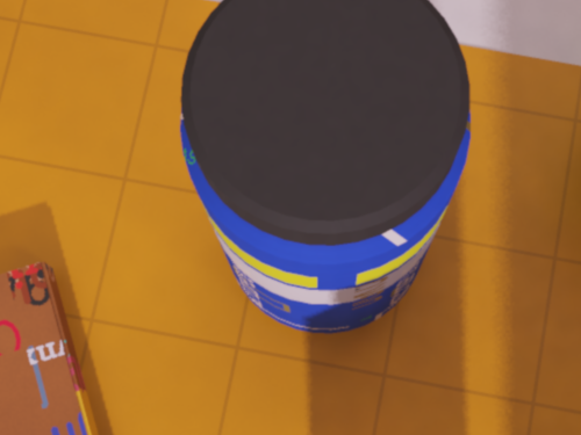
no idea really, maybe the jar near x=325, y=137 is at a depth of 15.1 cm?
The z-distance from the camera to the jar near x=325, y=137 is 21 cm.
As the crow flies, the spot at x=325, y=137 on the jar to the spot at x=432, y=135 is 2 cm.
